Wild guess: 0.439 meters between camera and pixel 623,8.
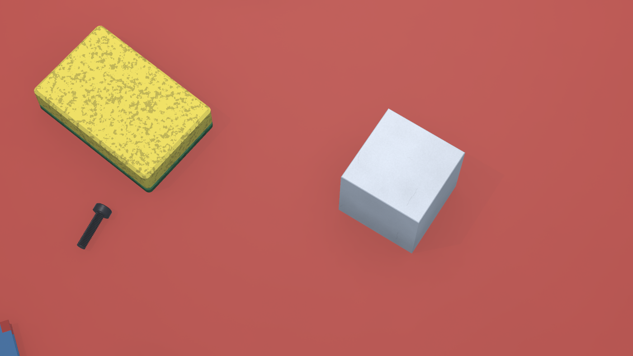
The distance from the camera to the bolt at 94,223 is 0.836 meters.
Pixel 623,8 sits 0.909 meters from the camera.
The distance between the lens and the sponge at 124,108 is 0.848 meters.
